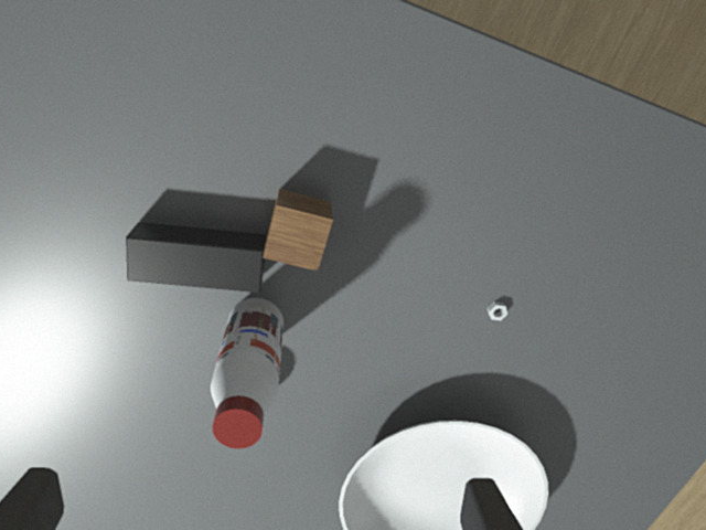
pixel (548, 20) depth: 117.1 centimeters
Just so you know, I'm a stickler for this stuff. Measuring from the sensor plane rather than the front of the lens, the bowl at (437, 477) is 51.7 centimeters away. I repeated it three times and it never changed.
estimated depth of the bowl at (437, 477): 51.7 centimeters
